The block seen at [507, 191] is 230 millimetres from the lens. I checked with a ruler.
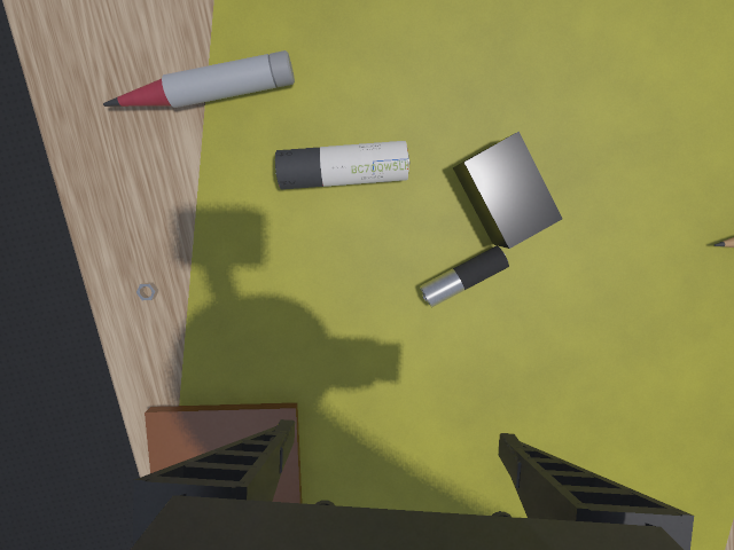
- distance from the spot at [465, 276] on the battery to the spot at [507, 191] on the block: 51 millimetres
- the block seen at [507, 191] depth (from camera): 230 millimetres
